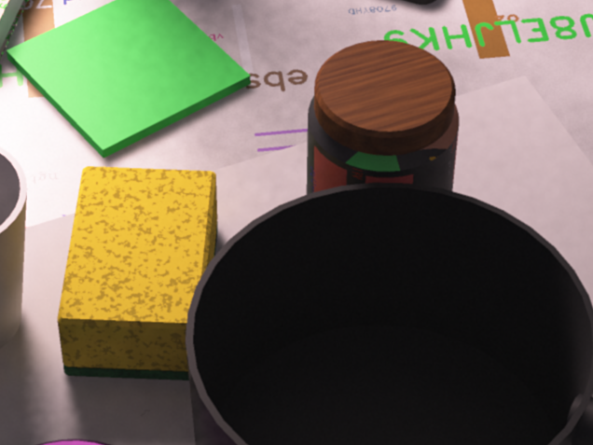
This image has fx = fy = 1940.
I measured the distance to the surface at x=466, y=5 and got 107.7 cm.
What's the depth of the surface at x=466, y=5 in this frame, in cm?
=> 107.7 cm
